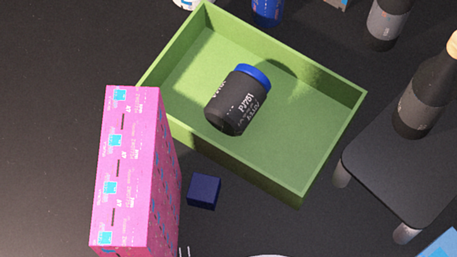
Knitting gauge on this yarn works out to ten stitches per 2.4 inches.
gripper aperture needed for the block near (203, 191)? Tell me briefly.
Approximately 1.7 inches.
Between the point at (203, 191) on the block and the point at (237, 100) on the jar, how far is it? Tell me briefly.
About 5.8 inches, straight-line.
